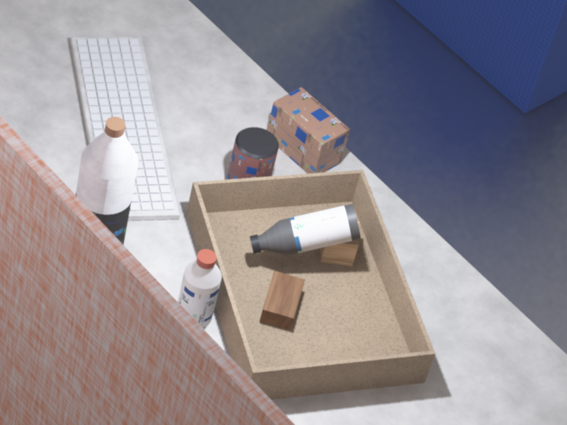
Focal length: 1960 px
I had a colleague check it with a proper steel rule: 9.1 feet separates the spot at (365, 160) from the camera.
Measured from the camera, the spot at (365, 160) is 9.1 feet away.
